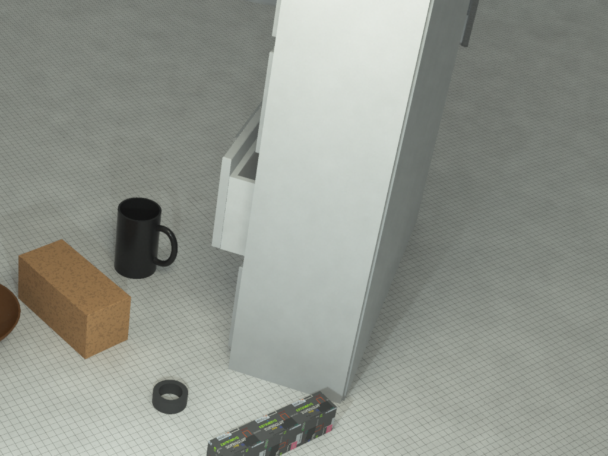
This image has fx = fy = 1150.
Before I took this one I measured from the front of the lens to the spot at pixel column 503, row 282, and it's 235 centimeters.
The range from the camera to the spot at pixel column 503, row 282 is 235 centimeters.
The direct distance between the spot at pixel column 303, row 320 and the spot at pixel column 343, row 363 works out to 10 centimeters.
